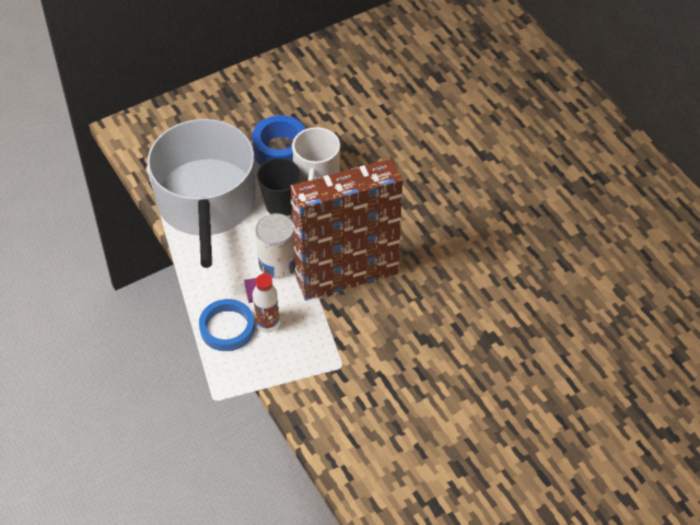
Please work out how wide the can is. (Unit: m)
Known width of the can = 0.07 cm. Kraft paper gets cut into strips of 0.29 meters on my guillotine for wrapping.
Roughly 0.07 meters. The 0.07 cm figure must have the wrong number or unit.

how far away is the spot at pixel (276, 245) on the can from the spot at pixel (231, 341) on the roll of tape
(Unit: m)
Straight line: 0.19 meters.

